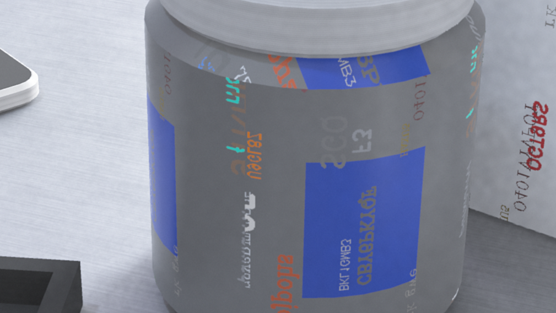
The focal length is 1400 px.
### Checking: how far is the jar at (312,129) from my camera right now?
31.5 centimetres

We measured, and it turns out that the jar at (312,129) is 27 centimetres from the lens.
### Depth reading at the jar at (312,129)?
27 centimetres

